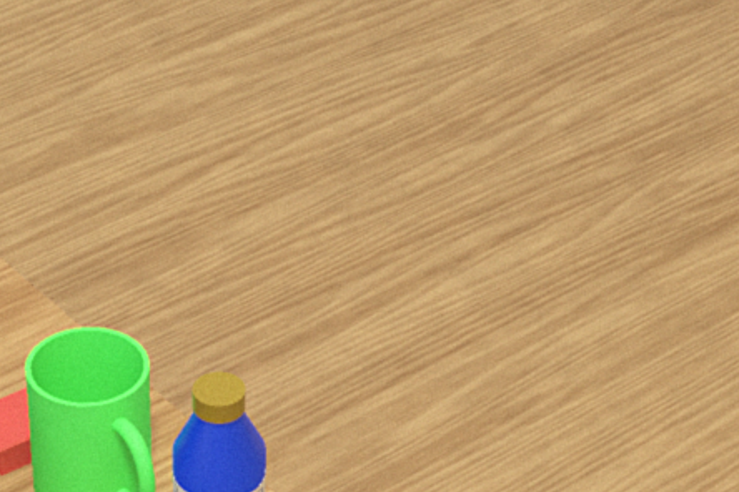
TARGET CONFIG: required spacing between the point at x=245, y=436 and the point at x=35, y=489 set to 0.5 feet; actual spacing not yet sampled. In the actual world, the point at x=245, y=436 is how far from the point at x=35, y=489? Approximately 0.6 feet.
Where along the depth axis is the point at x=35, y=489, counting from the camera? Approximately 4.9 feet.
